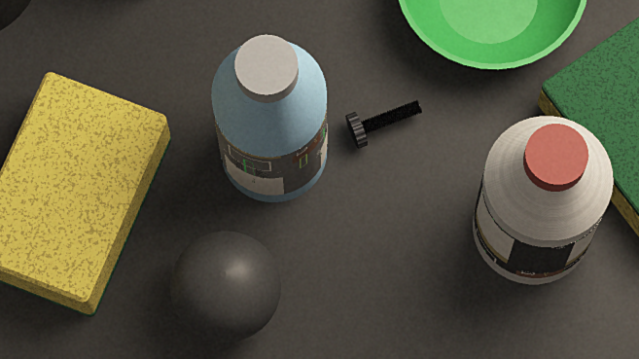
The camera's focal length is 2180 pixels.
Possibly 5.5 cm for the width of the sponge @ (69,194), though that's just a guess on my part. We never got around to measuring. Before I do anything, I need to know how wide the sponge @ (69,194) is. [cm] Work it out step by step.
Depth ≈ 113.0 cm
Edge pixels: (3, 164), (135, 222)
Size in pixels = √((135 - 3)² + (222 - 164)²) = 144 px
Physical size = depth · size in pixels / focal length = 113.0 · 144 / 2180 = 7.5 cm
